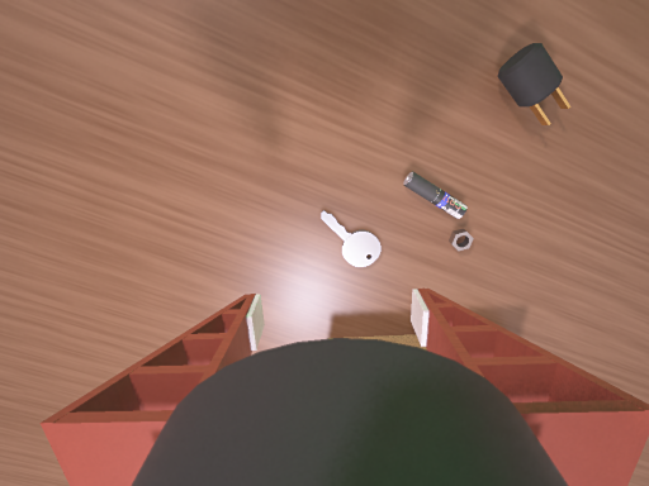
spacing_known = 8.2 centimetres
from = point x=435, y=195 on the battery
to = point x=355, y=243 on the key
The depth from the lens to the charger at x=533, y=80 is 23.1 centimetres.
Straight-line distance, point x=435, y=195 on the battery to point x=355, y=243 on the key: 8.2 centimetres.
